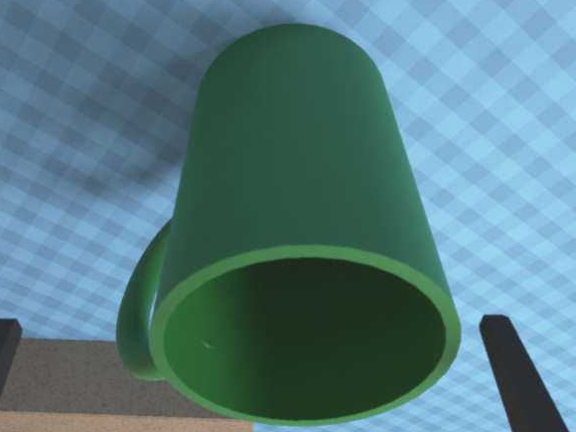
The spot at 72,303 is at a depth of 9.8in.
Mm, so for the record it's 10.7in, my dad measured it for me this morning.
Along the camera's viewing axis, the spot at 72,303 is 10.7in out.
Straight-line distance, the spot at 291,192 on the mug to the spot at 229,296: 2.6in.
